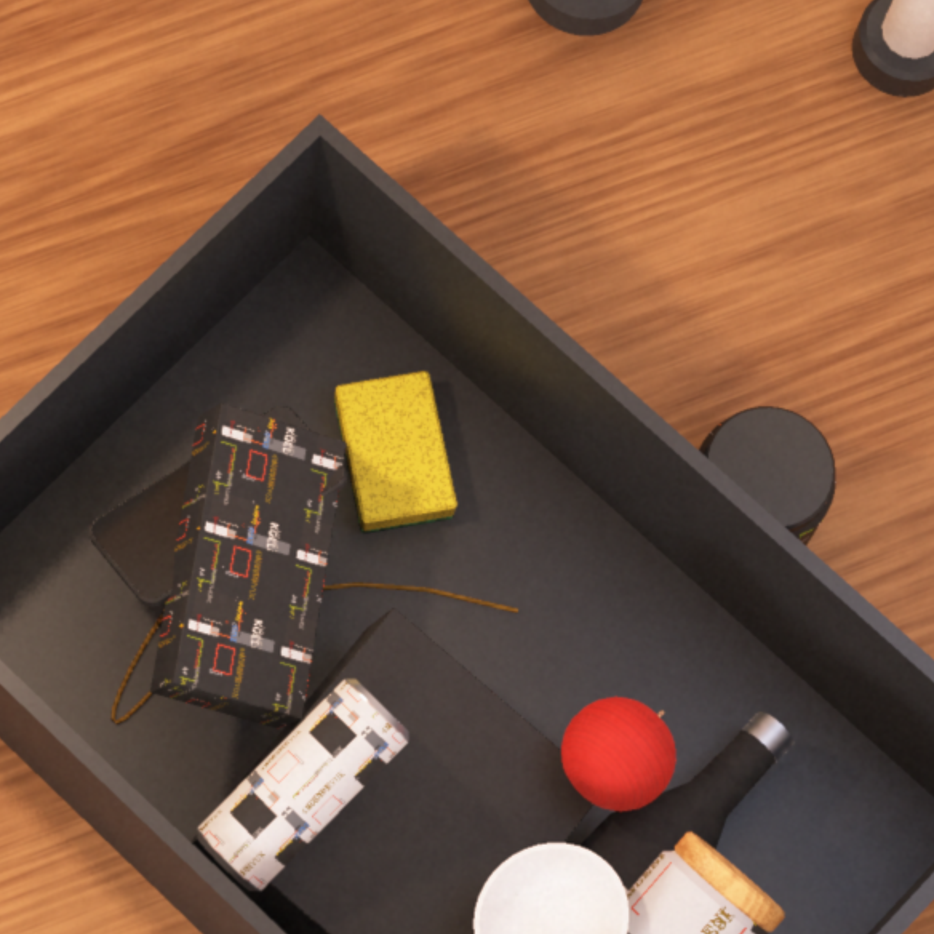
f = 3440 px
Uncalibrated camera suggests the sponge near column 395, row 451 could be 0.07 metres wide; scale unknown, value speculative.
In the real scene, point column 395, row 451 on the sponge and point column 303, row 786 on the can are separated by 0.3 metres, point to point.
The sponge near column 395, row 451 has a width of 0.06 metres.
